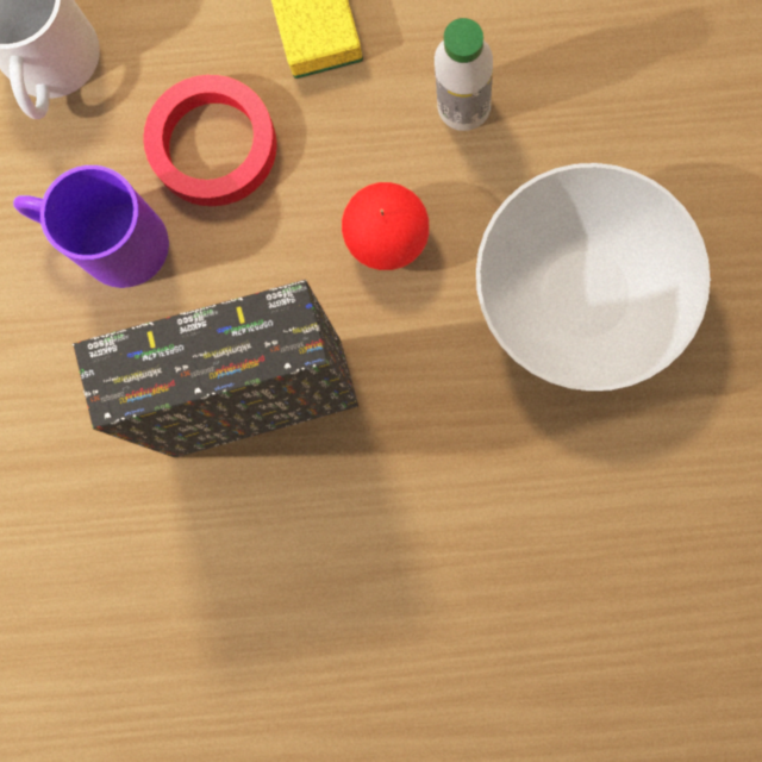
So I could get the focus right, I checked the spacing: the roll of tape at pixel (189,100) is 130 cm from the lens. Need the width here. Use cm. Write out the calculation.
Distance from the camera ≈ 130.0 cm, as given
Edge pixels: (152, 169), (267, 112)
Size in pixels = sqrt((267 - 152)^2 + (169 - 112)^2) = 128 px
Focal length ≈ 1150 px
True size = distance from the camera * size in pixels / focal length = 130.0 * 128 / 1150 = 14.5 cm
